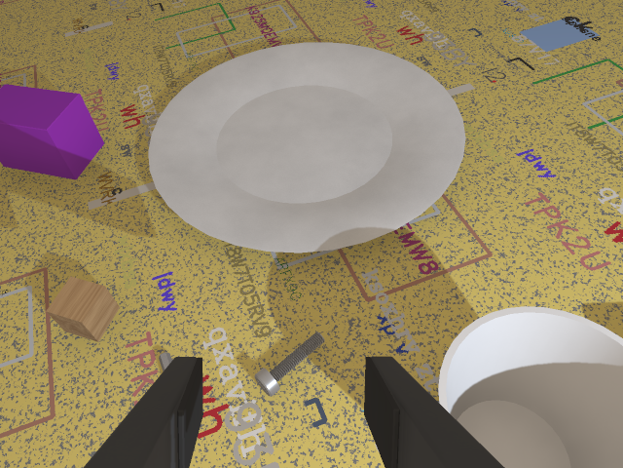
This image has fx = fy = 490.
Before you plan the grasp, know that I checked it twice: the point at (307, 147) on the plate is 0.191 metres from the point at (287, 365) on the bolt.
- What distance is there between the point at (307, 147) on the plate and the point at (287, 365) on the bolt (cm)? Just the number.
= 19.1
